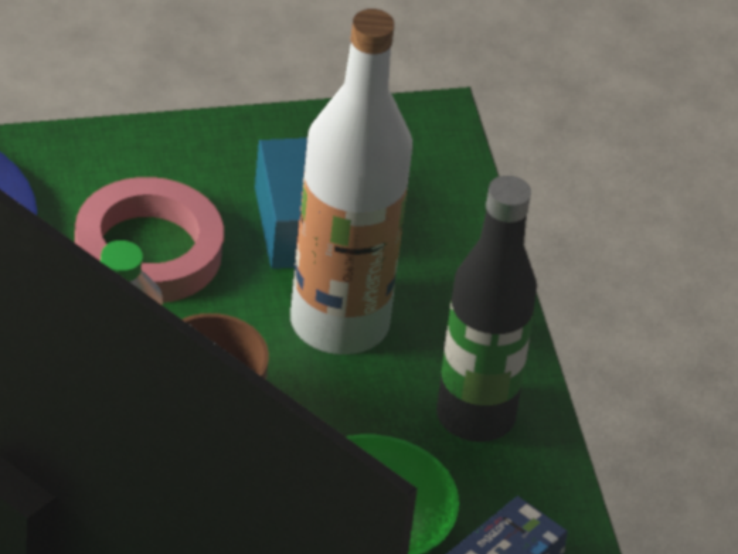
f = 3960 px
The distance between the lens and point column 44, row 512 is 249 centimetres.
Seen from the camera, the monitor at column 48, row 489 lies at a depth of 250 centimetres.
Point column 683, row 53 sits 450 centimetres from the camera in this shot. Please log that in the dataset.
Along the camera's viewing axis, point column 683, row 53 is 450 centimetres out.
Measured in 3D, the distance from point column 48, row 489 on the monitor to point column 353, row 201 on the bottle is 47 centimetres.
